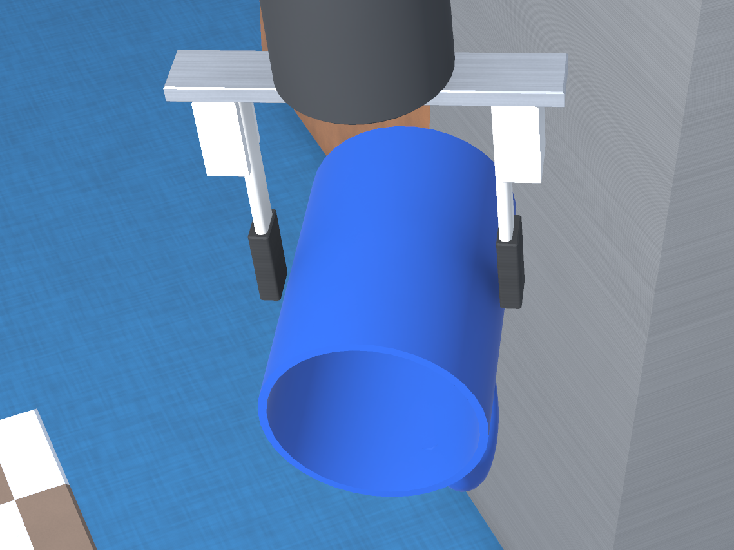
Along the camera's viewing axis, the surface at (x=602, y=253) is 134.5cm out.
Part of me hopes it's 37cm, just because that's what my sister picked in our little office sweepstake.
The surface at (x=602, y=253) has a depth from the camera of 134.5cm.
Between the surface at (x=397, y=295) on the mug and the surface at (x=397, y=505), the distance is 125.5cm.
